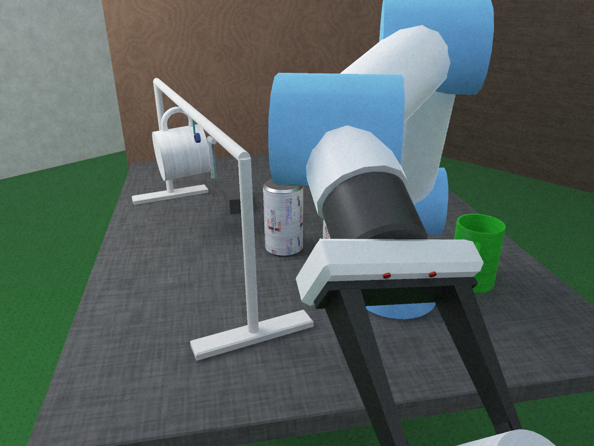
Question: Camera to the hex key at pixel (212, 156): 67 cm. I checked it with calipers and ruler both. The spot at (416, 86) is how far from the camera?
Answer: 41.6 cm

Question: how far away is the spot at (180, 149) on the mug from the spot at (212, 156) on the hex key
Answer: 17.2 cm

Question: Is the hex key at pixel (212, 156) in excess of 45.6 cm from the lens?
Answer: Yes

